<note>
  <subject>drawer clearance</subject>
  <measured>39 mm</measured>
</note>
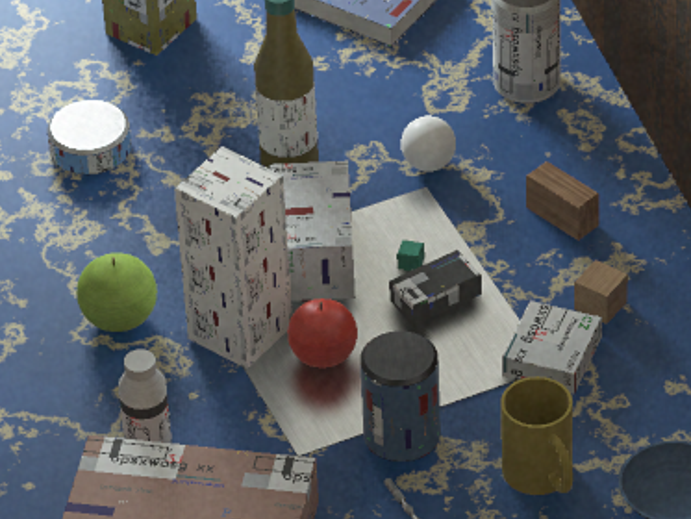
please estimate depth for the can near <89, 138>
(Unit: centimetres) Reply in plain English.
407 cm from the camera.
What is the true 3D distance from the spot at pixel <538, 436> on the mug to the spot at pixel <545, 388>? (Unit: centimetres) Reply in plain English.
About 6 cm apart.
